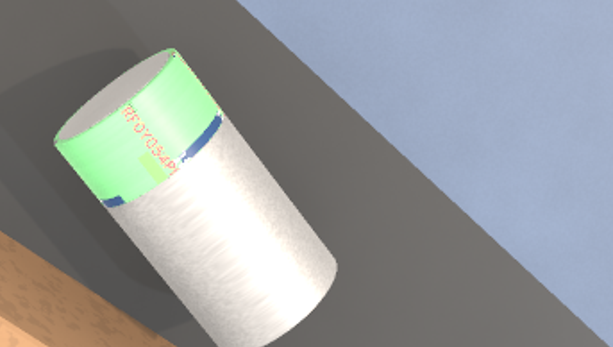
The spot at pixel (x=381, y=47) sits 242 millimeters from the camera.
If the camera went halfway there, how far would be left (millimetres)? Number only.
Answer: 121
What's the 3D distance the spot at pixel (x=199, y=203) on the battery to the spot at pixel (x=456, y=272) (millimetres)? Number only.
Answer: 67
